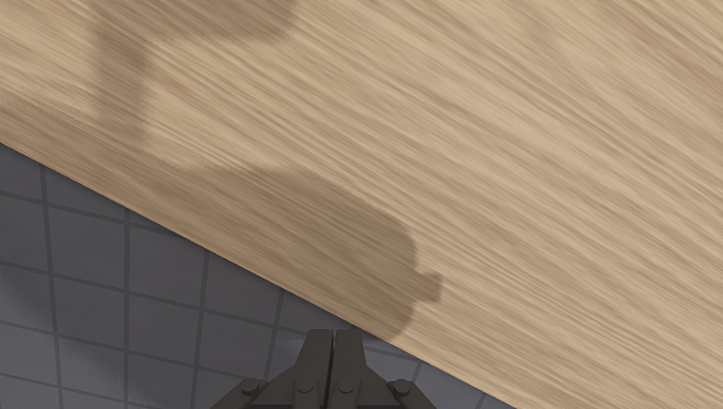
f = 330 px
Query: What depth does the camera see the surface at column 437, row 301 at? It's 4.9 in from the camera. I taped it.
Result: It's 4.9 in.
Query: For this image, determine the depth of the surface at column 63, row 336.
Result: That's 5.6 in.
